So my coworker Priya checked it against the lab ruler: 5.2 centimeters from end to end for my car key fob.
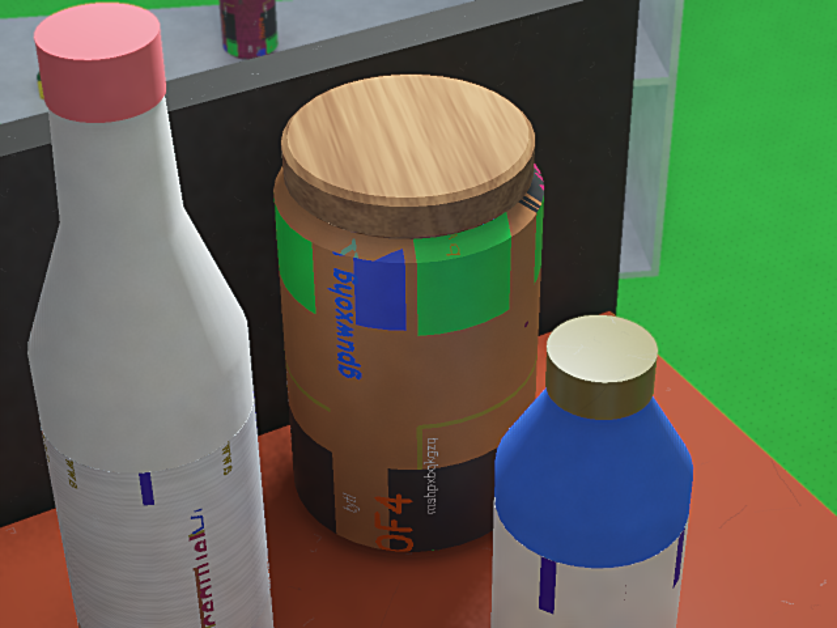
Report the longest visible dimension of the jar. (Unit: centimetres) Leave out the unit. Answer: 16.2
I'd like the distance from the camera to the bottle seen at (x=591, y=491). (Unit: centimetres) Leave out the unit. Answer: 46
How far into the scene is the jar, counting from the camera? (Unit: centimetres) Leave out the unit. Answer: 51.9
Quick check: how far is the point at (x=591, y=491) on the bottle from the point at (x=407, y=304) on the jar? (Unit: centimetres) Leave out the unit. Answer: 9.4
